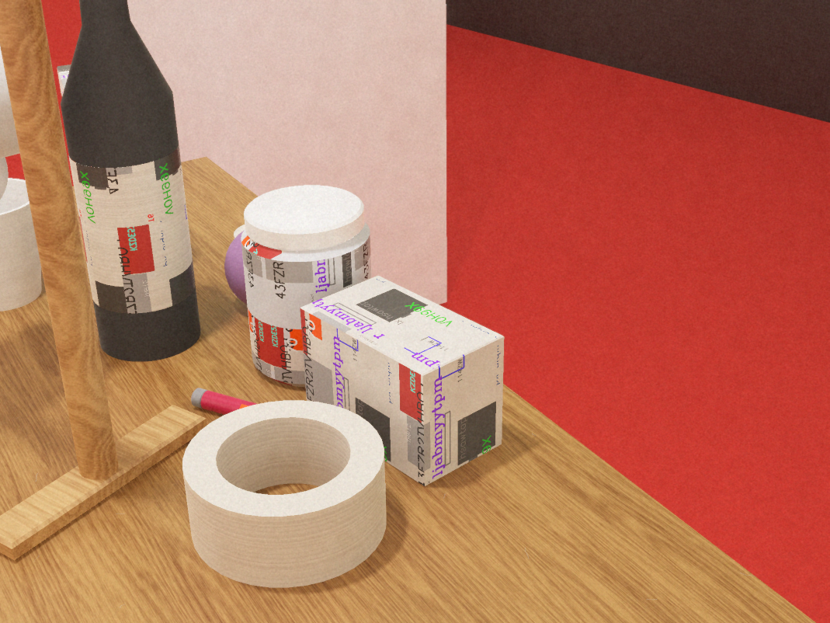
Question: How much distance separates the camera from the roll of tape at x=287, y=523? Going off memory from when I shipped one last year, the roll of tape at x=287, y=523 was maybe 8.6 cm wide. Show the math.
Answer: Real size ≈ 10.8 cm
Endpoints: (187, 503), (384, 484)
Size in the image = √((384 − 187)² + (503 − 484)²) = 198 px
Focal length ≈ 1180 px
Distance from the camera = focal length × real size ÷ size in the image = 1180 × 10.8 ÷ 198 = 64.4 cm
